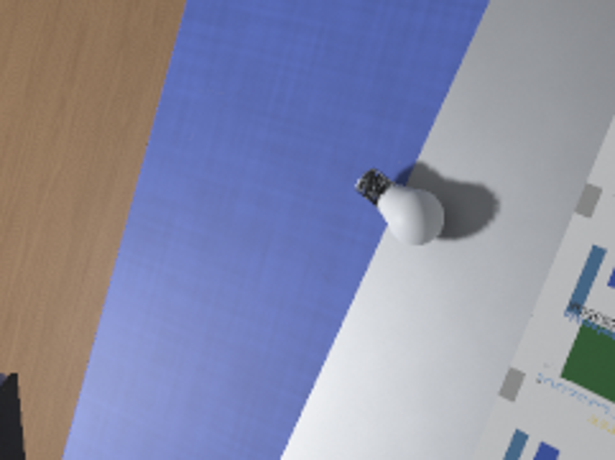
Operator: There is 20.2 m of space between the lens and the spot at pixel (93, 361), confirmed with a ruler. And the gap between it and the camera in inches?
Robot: About 20.2 inches, going by the photo. Is 20.2 m a typo?
